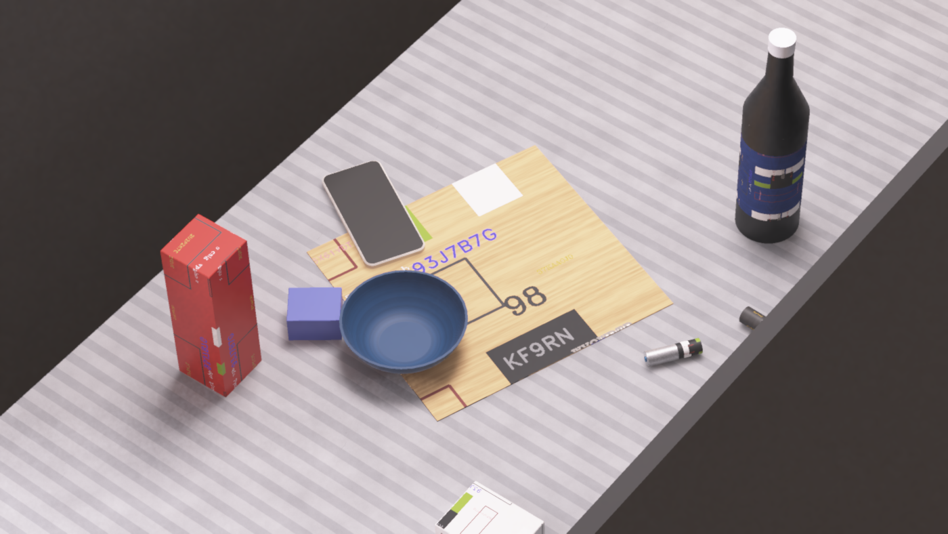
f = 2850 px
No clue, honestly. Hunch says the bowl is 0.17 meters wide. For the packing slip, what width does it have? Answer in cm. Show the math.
Distance ~ 322.7 cm
Edge pixels: (339, 321), (467, 321)
Apparent span = 467 - 339 = 128 px
Physical span = distance * apparent span / focal length = 322.7 * 128 / 2850 = 14.5 cm
